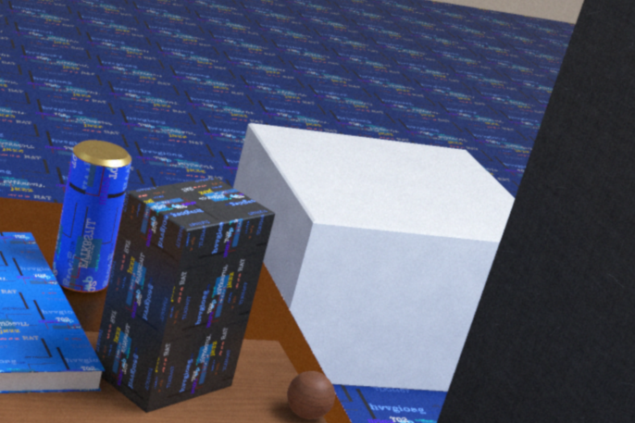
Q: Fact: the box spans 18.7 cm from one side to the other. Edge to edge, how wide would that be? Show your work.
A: Actual size = 18.7 cm (from the question)
There's nothing to calculate: the width is 18.7 cm.
